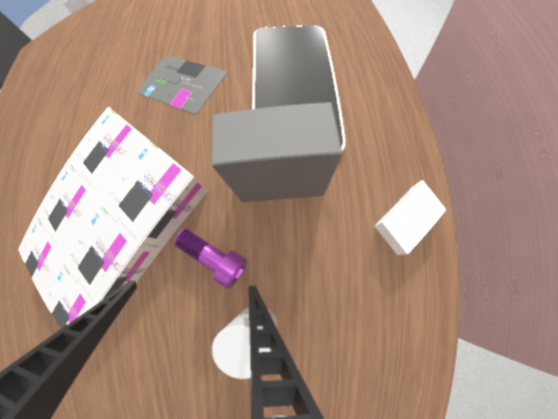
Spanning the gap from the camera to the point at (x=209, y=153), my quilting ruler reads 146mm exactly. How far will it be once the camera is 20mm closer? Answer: 126mm
